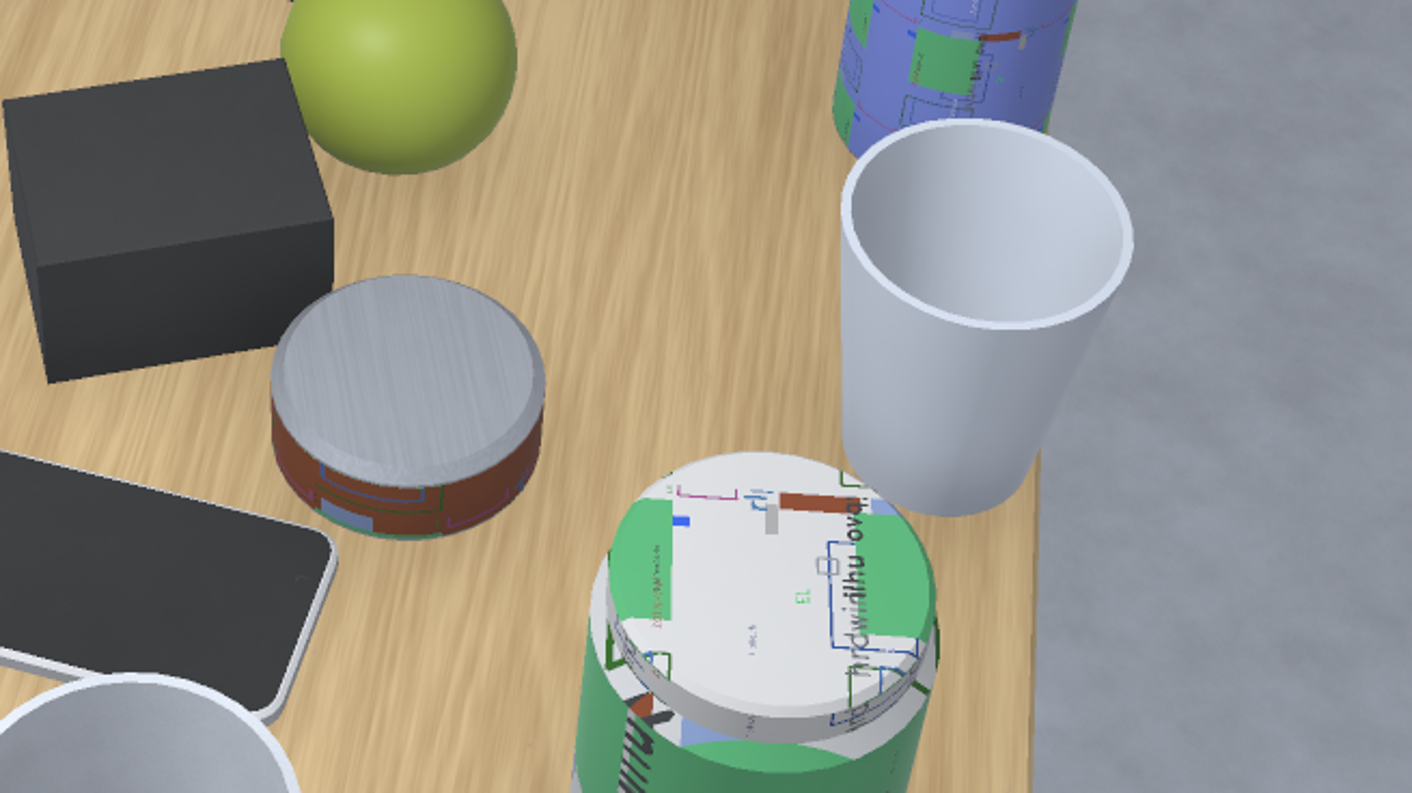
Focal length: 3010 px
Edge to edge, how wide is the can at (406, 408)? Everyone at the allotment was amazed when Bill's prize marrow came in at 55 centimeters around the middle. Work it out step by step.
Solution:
Depth: about 91.6 cm
Opposite edges: (272, 407), (542, 407)
Size in the image = 542 - 272 = 270 px
True size = depth * size in the image / focal length = 91.6 * 270 / 3010 = 8.2 cm
